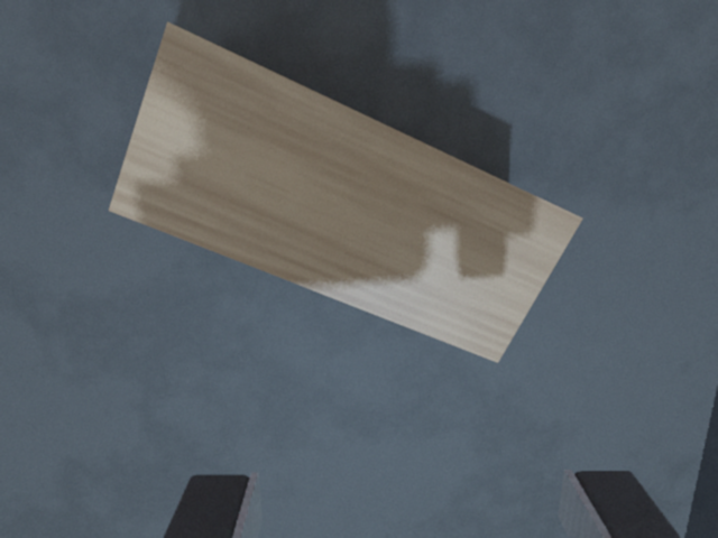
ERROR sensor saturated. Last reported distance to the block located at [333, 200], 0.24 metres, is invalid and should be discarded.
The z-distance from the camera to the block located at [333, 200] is 0.152 metres.
